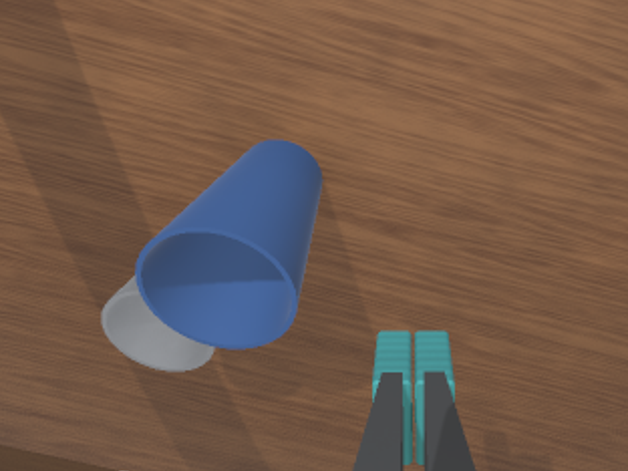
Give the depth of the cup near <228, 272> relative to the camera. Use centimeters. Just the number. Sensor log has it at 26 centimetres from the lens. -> 26
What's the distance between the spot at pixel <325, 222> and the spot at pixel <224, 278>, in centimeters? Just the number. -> 6.8
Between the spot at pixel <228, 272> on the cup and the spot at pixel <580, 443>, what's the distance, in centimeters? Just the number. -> 29.7
